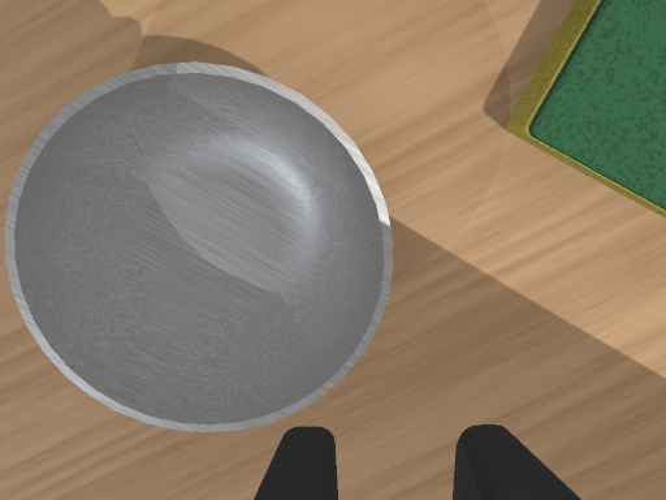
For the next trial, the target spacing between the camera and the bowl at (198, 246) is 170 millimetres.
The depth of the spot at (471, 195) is 221 millimetres.
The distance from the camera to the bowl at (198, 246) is 217 millimetres.
